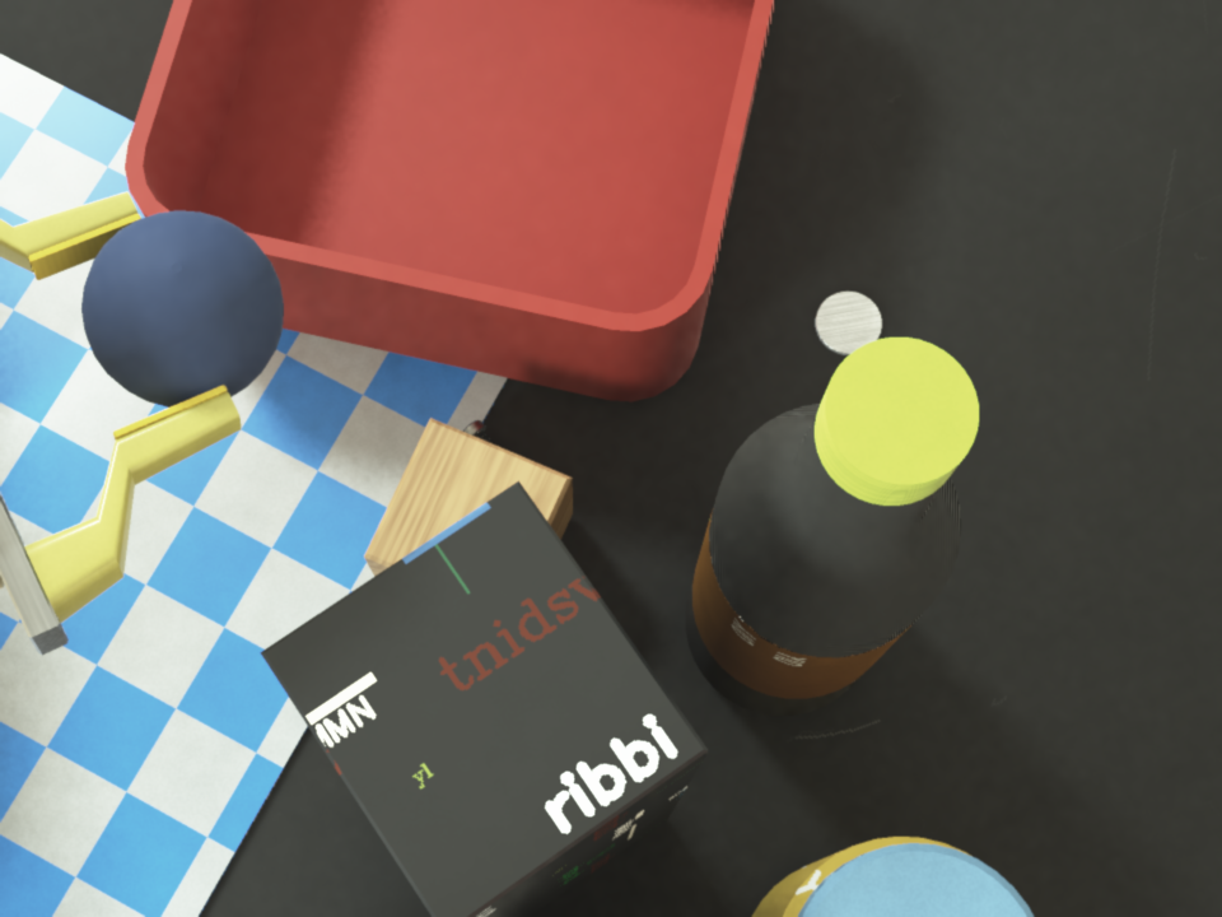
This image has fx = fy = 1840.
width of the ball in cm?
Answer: 3.9 centimetres.
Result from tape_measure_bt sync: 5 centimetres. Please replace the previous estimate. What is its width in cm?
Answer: 5 centimetres.
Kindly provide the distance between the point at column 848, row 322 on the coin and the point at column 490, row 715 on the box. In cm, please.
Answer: 34.5 centimetres.
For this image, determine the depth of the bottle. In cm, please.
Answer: 51.5 centimetres.
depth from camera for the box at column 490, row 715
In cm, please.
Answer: 49.1 centimetres.
